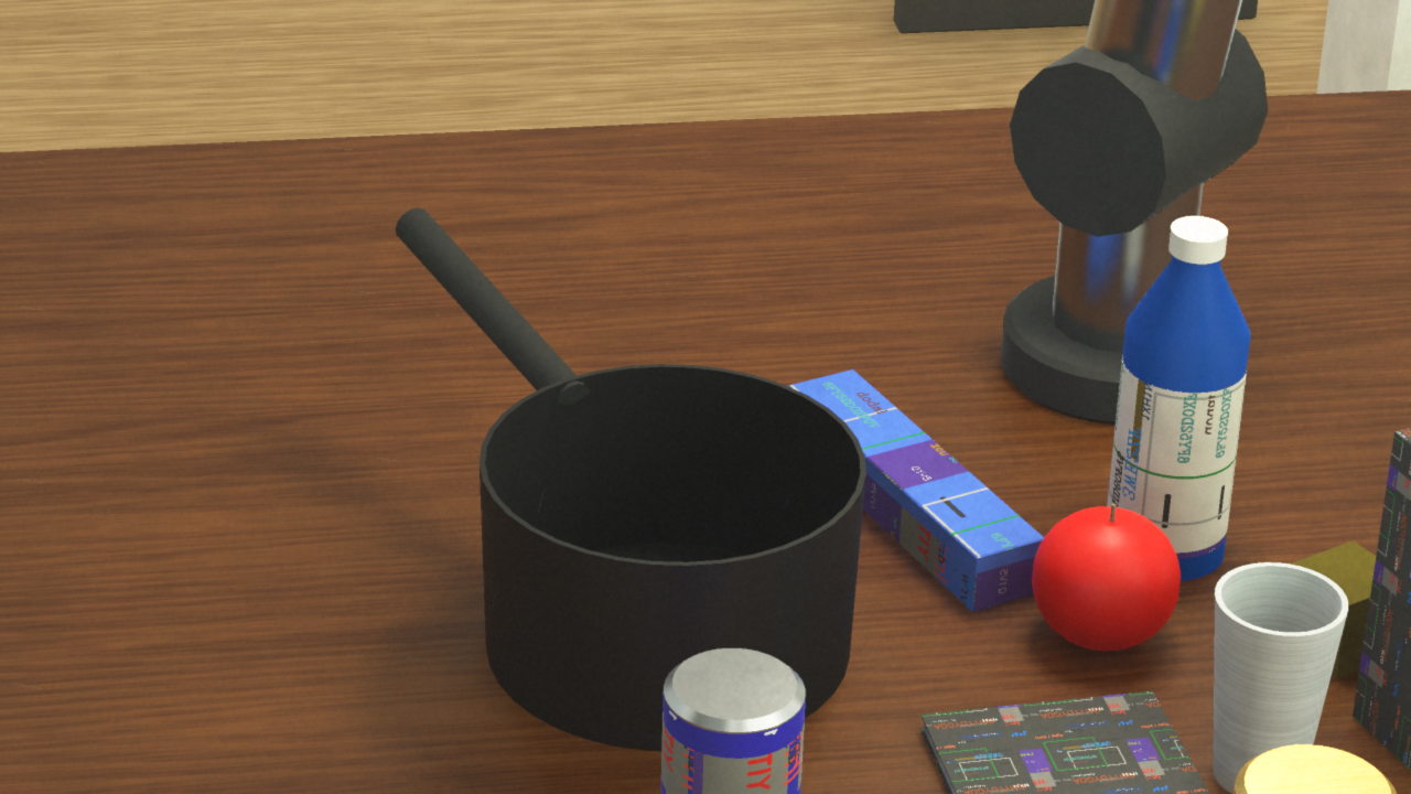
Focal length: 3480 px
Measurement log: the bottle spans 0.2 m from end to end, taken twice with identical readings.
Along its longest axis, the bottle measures 0.2 m.
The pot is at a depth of 2.2 m.
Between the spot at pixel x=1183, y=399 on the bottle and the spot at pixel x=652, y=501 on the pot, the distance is 0.3 m.
